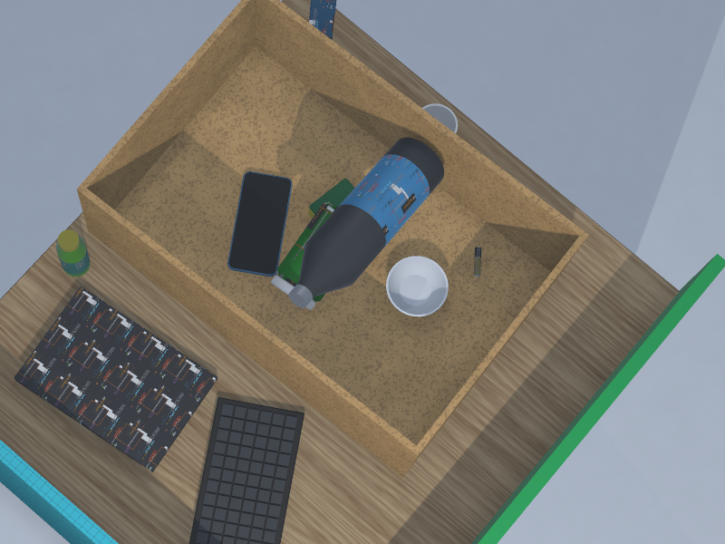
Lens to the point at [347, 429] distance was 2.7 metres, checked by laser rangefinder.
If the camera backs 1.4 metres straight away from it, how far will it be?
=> That comes to 4.1 metres.
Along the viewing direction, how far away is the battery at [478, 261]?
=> Depth: 2.8 metres.
